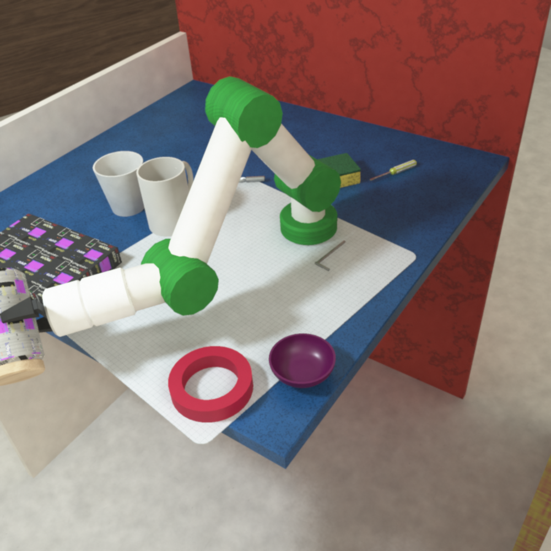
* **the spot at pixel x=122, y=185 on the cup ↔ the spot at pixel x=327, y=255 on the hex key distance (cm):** 39.4
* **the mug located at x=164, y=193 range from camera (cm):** 106.4
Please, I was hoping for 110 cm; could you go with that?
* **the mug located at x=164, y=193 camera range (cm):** 106.4
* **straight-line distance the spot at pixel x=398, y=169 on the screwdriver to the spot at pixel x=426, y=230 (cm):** 19.1
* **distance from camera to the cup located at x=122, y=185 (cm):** 112.8
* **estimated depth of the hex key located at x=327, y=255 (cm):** 105.1
